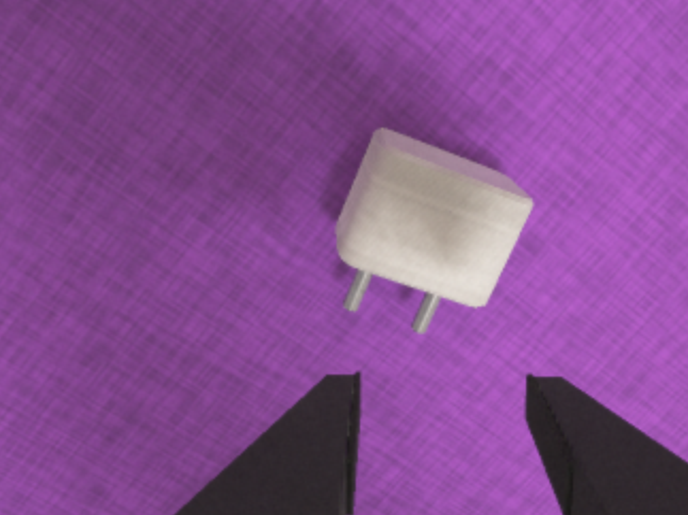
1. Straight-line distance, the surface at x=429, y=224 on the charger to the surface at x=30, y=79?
10.1 cm.
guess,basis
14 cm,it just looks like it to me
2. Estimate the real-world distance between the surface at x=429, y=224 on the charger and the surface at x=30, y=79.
10.1 cm.
